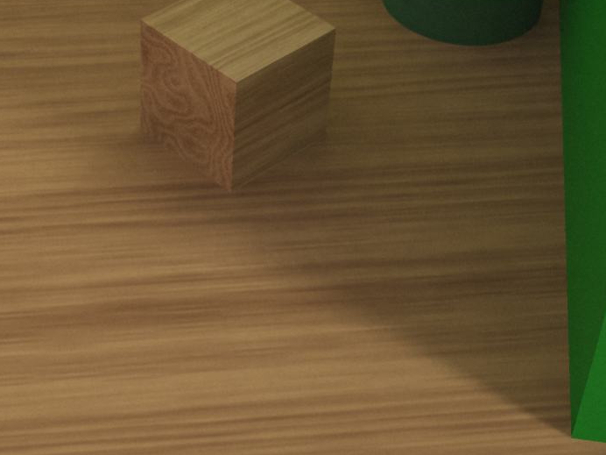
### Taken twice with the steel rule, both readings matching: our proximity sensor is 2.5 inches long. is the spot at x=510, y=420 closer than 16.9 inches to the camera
Yes

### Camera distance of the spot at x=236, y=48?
14.9 inches

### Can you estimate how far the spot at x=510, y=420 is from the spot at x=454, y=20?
5.6 inches

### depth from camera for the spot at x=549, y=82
17.1 inches

